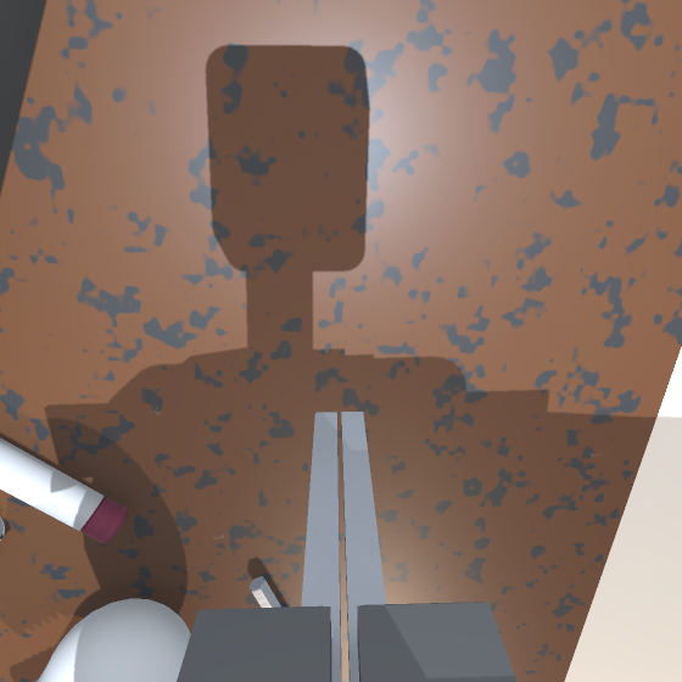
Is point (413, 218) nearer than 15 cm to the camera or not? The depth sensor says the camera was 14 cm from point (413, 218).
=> yes
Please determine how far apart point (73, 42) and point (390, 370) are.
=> around 12.3 cm
